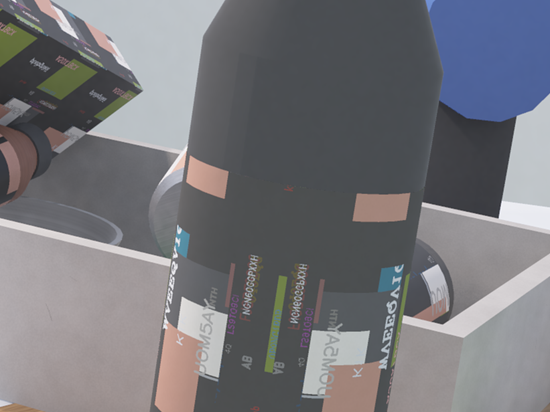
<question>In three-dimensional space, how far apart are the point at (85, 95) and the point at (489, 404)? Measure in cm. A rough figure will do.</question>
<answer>31 centimeters</answer>
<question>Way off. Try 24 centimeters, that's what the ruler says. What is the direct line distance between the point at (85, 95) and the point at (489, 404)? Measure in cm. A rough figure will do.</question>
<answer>24 centimeters</answer>
